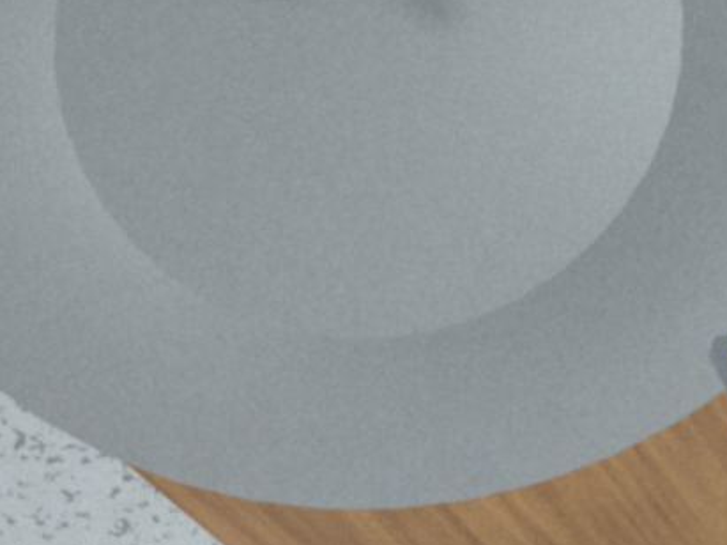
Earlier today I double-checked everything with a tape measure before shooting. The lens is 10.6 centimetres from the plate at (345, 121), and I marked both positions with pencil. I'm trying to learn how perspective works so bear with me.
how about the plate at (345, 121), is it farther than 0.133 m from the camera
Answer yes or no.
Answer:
no
